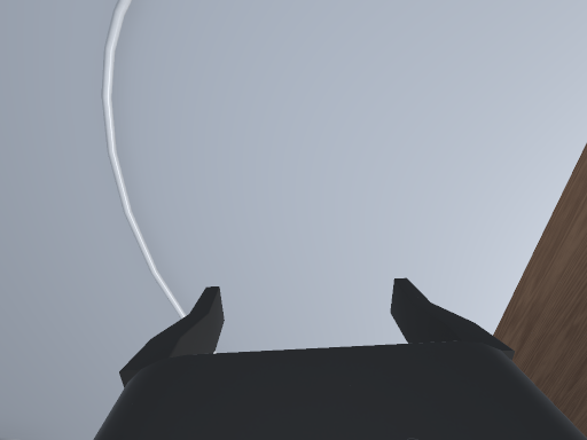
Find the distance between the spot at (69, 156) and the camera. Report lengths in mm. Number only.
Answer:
151
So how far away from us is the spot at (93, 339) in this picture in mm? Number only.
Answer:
202
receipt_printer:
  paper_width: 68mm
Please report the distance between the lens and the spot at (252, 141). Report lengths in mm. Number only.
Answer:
152
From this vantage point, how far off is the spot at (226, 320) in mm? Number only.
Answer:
199
